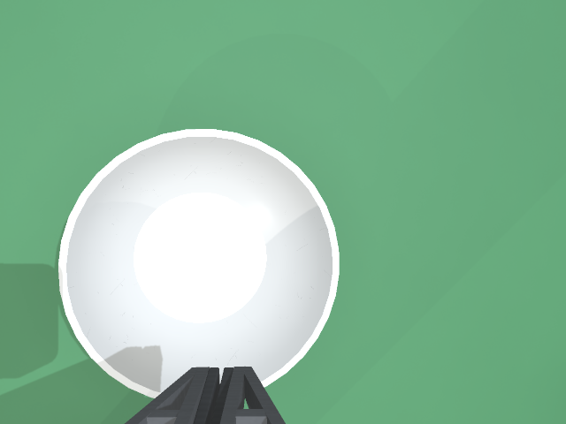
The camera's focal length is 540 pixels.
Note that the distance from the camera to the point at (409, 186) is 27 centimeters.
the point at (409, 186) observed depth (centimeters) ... 27
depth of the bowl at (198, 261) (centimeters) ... 25
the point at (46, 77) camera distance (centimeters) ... 23
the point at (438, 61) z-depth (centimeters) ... 27
